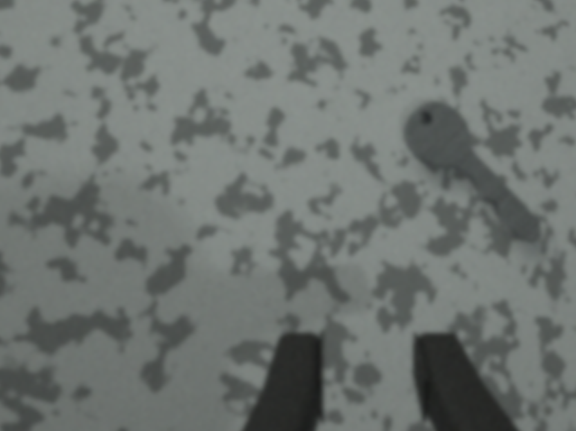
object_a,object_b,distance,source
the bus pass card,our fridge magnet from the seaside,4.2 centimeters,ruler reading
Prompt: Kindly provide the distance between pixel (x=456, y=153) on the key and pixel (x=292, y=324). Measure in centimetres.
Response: 6.4

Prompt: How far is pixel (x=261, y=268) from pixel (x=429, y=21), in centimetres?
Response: 8.9

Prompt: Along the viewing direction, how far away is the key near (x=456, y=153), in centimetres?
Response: 18.2

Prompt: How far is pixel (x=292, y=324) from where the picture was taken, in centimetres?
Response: 16.8

